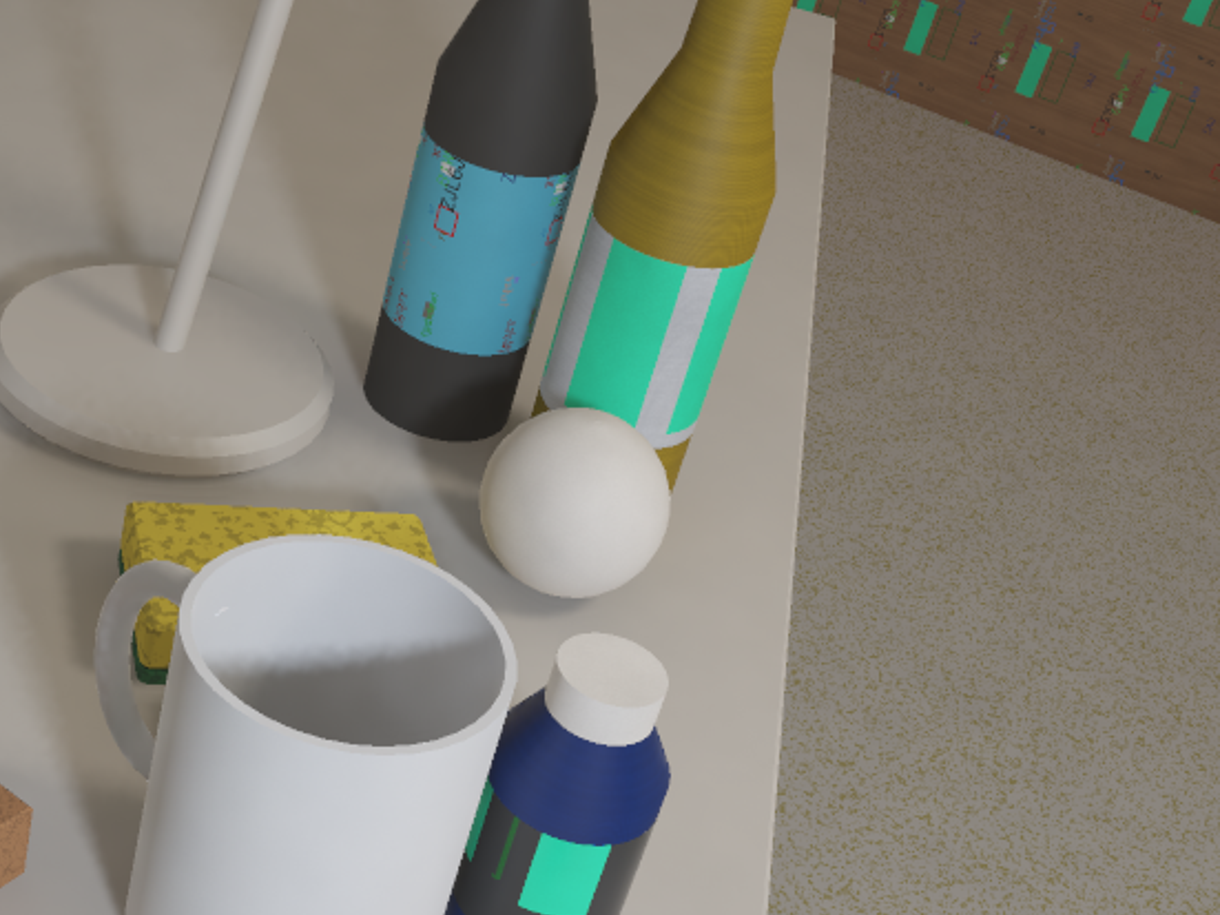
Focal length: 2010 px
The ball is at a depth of 67.4 cm.
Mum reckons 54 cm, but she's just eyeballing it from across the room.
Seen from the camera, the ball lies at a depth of 67.4 cm.
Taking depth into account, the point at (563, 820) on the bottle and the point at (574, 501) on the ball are 17.4 cm apart.
